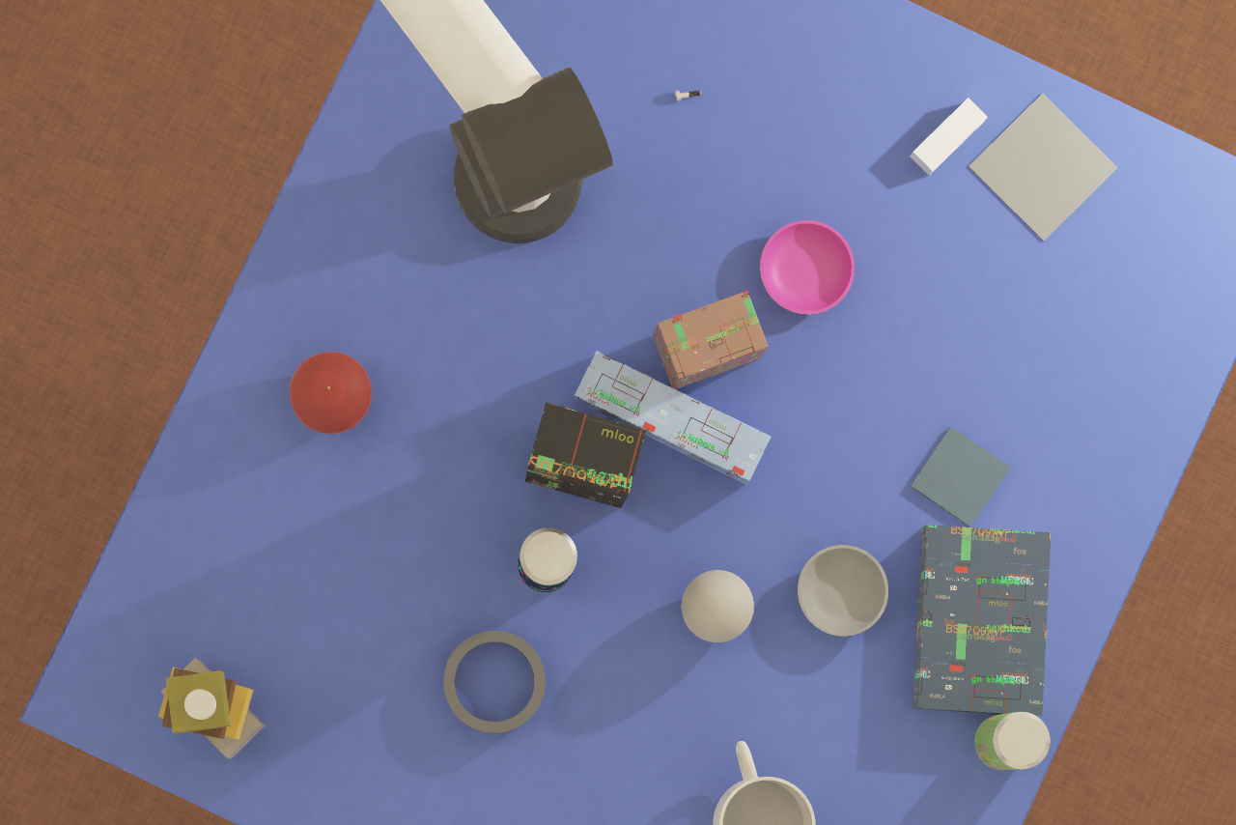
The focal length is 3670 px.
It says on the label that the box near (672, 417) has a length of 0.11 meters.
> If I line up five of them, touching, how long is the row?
0.55 meters
